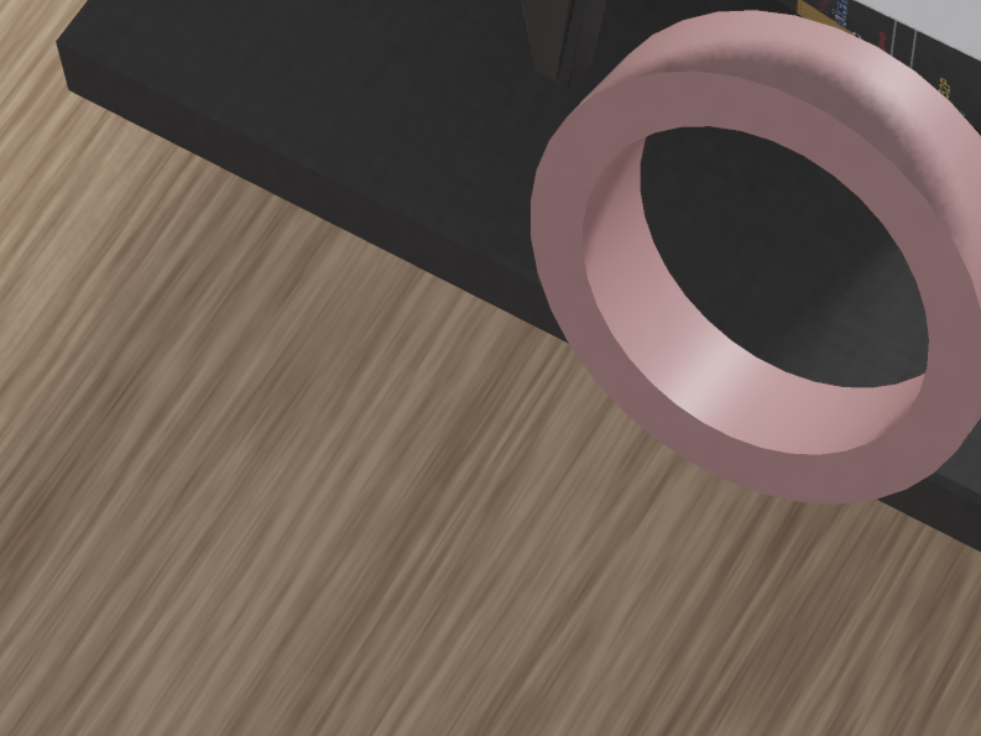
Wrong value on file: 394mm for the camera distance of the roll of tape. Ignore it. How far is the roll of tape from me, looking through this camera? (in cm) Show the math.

True size ~ 9.8 cm
Edges: (607, 77), (966, 436)
Size in pixels = sqrt((966 - 607)**2 + (436 - 77)**2) = 508 px
Focal length ~ 3410 px
Depth = focal length * true size / size in pixels = 3410 * 9.8 / 508 = 65.8 cm
